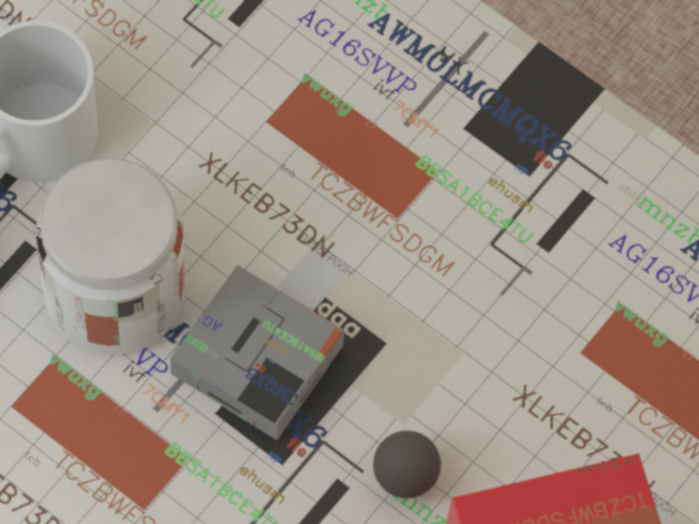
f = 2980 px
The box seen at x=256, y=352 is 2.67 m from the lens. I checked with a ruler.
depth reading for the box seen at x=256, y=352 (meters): 2.67
